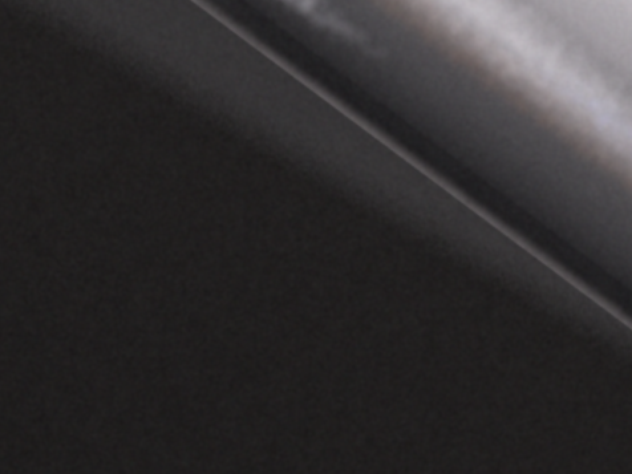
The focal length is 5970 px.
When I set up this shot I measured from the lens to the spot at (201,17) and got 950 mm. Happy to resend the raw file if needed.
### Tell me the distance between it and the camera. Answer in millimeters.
950 mm

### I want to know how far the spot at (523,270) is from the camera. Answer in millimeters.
928 mm

